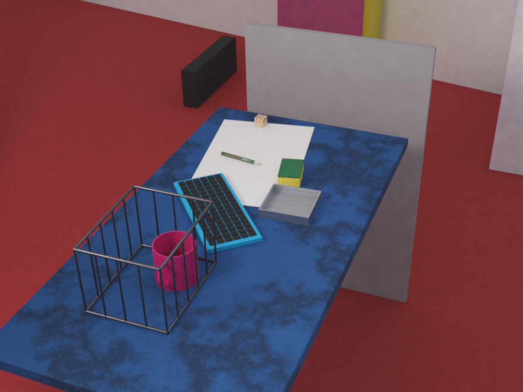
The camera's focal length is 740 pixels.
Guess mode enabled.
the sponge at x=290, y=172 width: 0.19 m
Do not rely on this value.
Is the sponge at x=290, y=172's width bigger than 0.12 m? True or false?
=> False.
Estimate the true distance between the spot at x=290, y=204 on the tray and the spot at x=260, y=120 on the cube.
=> Close to 0.41 m.
